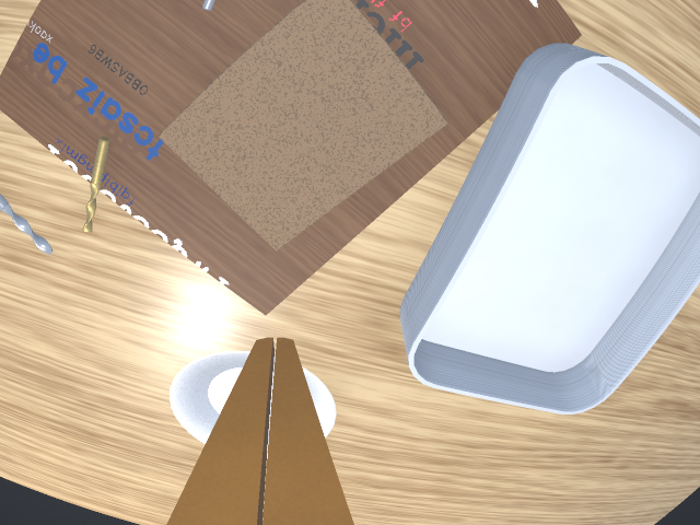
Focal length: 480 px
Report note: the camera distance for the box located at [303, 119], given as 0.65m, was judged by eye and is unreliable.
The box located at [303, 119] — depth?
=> approx. 0.292m
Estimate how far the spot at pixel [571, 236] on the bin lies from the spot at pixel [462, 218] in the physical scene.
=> approx. 0.113m
